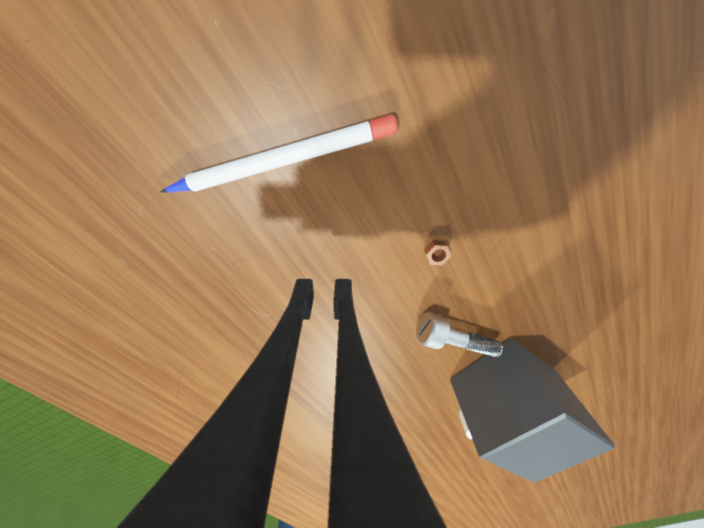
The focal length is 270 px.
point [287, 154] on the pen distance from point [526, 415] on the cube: 202 mm
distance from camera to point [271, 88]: 121 mm
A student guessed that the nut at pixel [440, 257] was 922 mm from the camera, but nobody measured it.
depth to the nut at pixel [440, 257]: 163 mm
